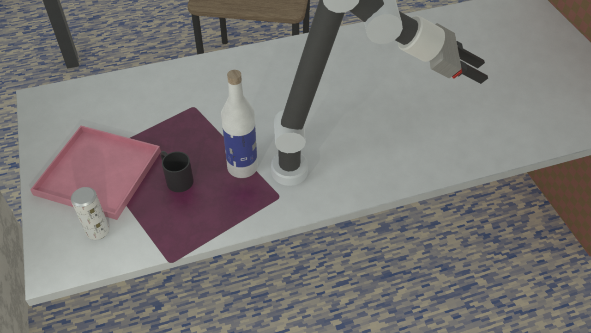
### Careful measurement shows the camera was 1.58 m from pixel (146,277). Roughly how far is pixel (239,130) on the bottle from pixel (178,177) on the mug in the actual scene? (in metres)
The direct distance between pixel (239,130) on the bottle and pixel (178,177) on the mug works out to 0.15 m.

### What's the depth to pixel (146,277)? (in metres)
Pixel (146,277) is at a depth of 1.58 m.

